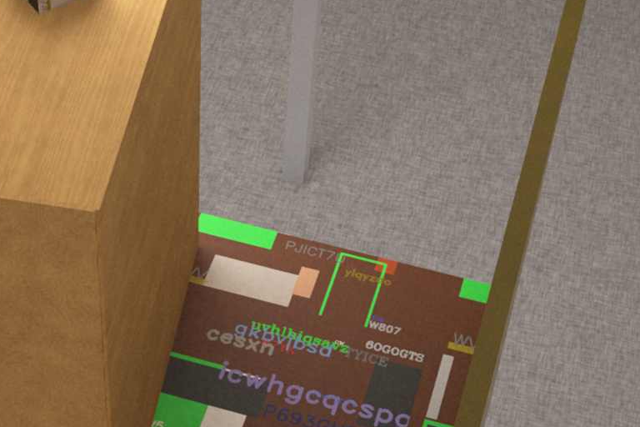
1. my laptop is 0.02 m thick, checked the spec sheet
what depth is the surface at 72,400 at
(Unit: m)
1.56 m
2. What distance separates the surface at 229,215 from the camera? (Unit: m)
3.11 m
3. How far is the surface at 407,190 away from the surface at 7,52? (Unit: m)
1.77 m
